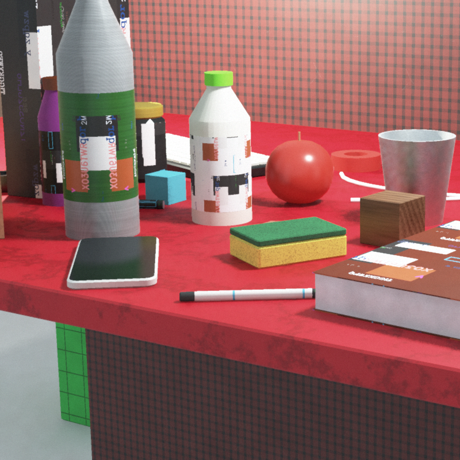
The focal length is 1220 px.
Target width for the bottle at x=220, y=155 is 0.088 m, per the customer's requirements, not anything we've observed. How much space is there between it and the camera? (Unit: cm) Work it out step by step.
Real size ≈ 6.4 cm
Edge pixels: (190, 149), (250, 147)
Size in the image = √((250 − 190)² + (149 − 147)²) = 60 px
Distance from the camera = focal length × real size ÷ size in the image = 1220 × 6.4 ÷ 60 = 130.1 cm
